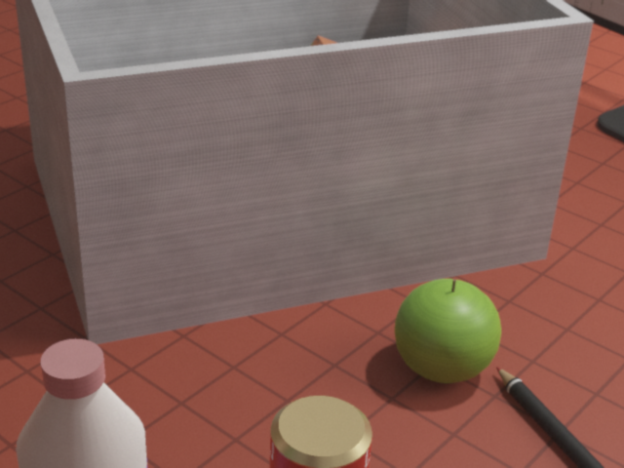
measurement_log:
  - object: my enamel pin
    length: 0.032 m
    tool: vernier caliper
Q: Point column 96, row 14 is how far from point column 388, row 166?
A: 0.335 m
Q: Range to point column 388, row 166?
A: 0.807 m
